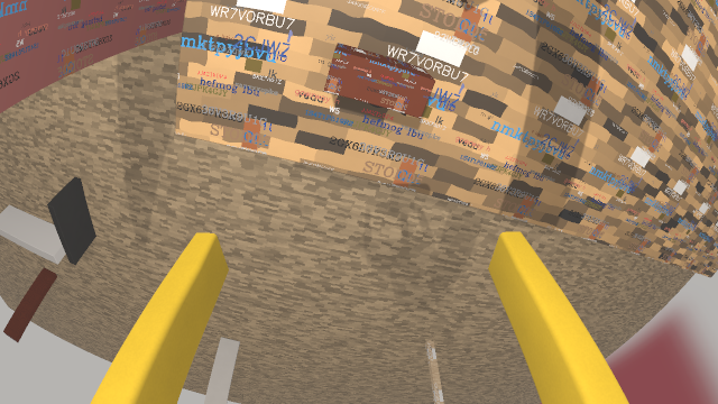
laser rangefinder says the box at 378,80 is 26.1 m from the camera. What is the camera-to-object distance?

I think there's been a mix-up: it looks like 26.1 cm, not 26.1 m.

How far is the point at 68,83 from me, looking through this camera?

107.7 cm

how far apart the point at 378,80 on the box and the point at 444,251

161.5 cm

